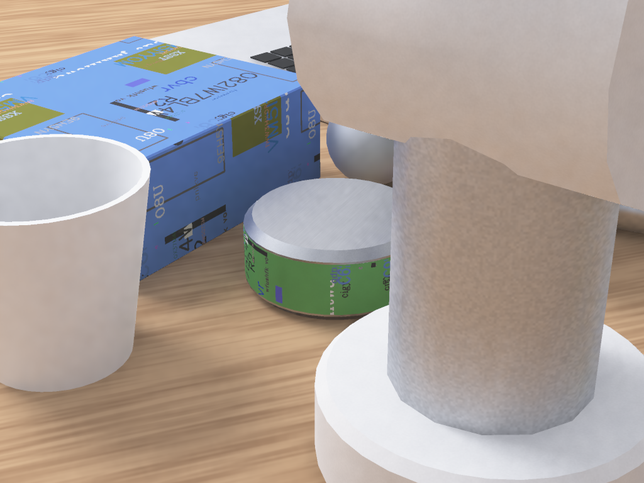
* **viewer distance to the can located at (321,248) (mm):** 473
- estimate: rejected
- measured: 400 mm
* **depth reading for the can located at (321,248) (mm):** 400
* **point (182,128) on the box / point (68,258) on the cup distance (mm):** 121
